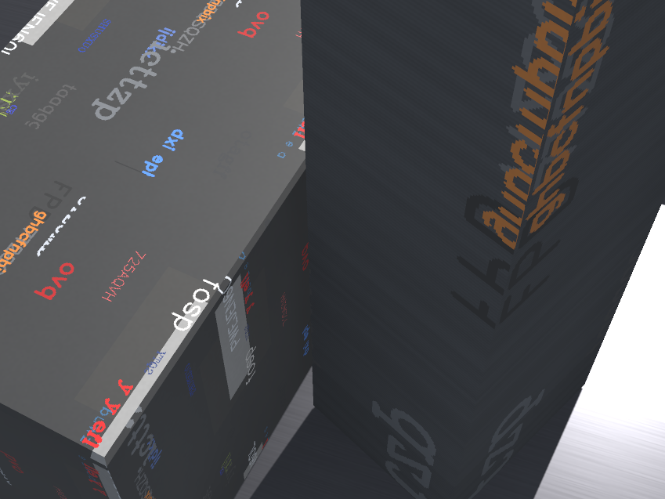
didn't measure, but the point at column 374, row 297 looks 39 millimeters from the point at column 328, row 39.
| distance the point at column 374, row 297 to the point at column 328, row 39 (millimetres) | 52 |
